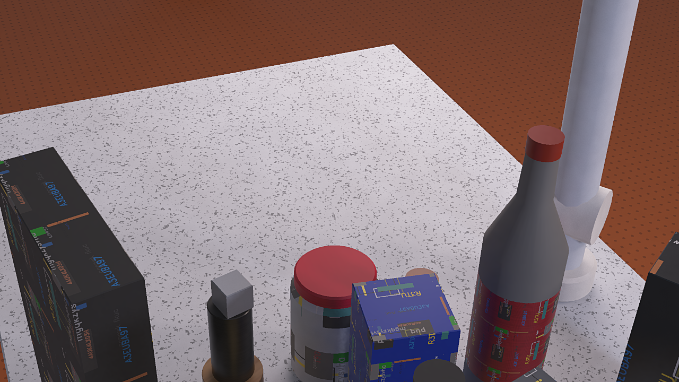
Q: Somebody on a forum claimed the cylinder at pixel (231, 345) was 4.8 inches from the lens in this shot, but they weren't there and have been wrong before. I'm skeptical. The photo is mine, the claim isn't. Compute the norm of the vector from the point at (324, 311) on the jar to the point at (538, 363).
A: around 8.2 inches
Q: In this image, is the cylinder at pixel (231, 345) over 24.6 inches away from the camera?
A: yes
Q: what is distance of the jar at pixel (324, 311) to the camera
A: around 33.4 inches
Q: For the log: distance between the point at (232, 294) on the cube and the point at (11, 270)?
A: around 15.5 inches
